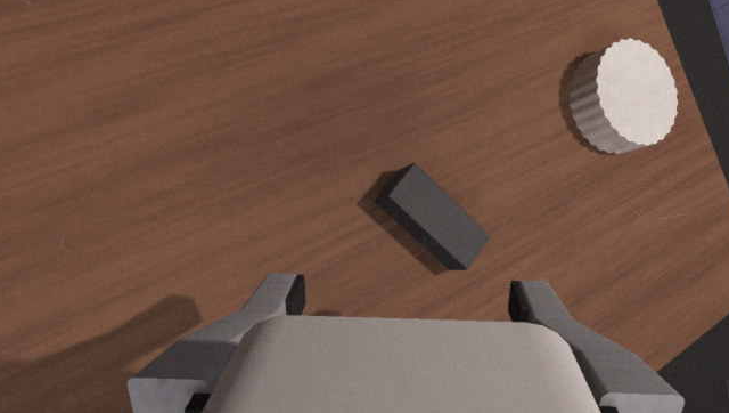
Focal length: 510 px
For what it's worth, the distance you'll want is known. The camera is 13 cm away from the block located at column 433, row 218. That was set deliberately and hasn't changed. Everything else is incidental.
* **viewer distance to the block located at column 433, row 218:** 13 cm.
